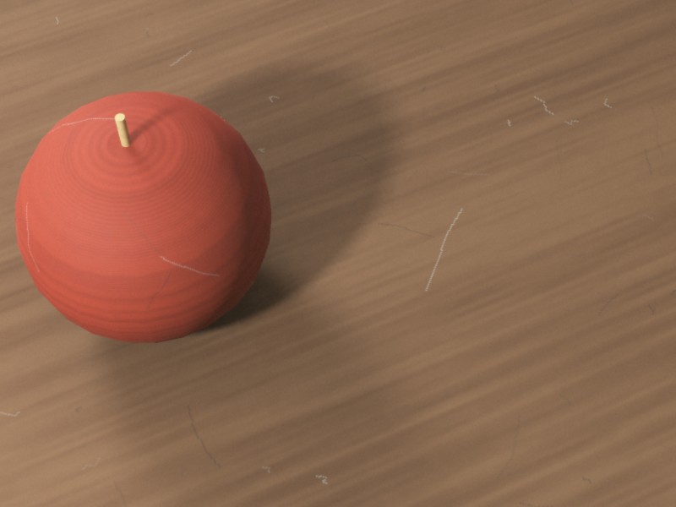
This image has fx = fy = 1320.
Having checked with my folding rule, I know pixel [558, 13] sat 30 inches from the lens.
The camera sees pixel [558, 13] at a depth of 30 inches.
